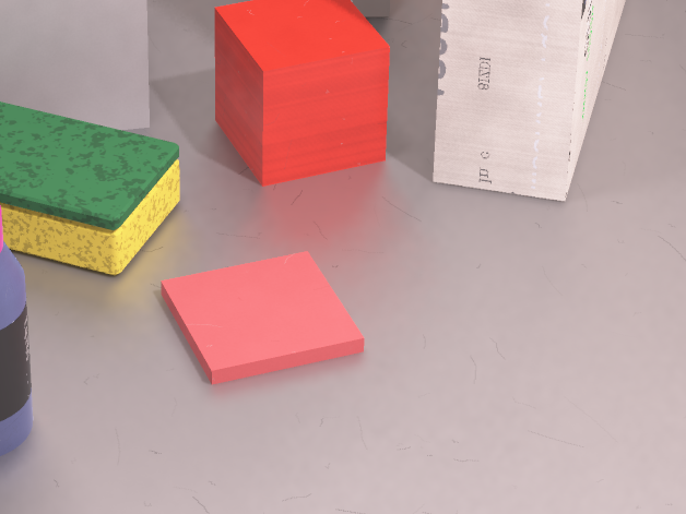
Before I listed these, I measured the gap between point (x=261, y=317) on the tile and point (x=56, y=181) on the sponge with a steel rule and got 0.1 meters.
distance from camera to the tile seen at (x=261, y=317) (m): 0.947
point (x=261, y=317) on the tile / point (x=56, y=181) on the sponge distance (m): 0.1
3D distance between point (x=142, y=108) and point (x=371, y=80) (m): 0.102
